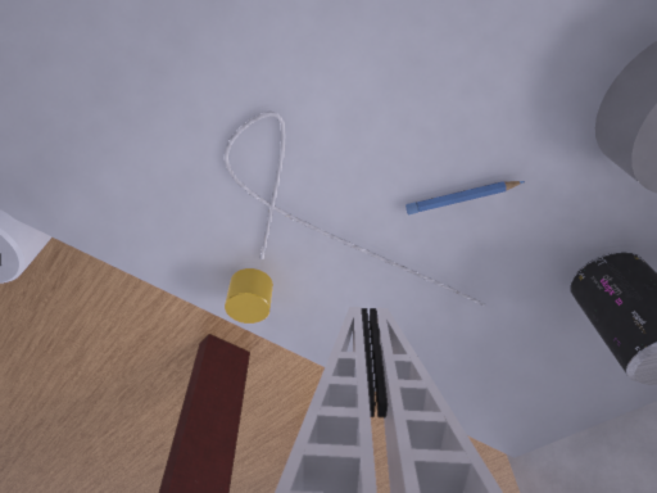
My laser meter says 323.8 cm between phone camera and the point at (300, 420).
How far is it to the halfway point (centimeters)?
161.9 centimeters
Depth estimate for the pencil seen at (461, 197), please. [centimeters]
45 centimeters
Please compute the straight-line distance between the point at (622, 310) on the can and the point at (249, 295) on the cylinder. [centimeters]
44.5 centimeters
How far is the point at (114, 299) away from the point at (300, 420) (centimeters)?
177 centimeters
